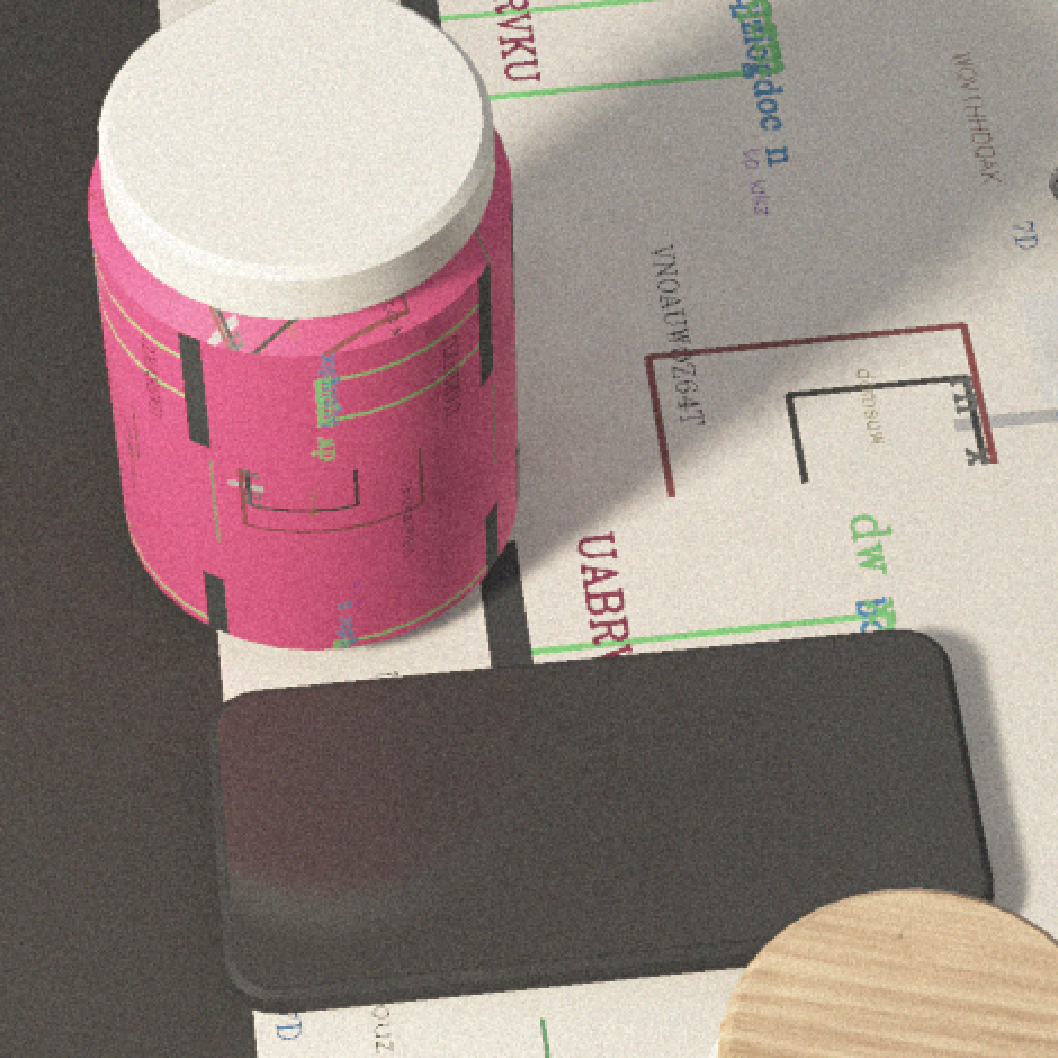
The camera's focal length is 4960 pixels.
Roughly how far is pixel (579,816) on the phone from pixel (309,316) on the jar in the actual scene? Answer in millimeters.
120mm
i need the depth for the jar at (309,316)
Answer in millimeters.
917mm
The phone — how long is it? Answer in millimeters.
148mm
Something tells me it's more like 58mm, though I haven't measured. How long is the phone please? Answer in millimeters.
148mm
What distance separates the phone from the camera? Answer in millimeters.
964mm
